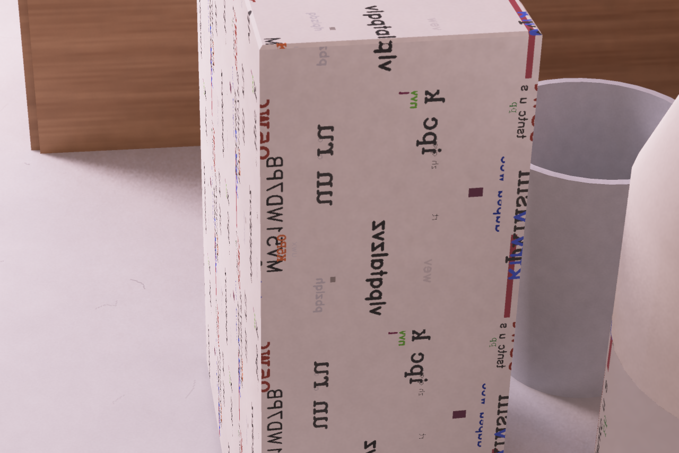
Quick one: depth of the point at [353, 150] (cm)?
About 36.2 cm
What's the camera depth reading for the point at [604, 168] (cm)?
About 58.3 cm
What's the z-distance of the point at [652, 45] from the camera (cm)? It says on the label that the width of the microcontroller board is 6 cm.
About 72.5 cm
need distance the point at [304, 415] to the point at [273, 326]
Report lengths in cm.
About 2.8 cm
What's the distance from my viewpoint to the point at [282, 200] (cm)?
About 36.5 cm
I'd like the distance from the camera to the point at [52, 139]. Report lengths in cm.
About 70.8 cm
